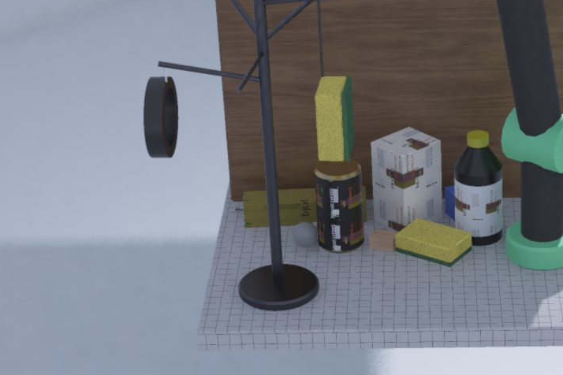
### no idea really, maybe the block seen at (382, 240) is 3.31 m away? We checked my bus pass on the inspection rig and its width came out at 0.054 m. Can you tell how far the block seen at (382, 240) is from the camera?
2.45 m.

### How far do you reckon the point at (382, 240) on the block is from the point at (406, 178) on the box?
0.09 m.

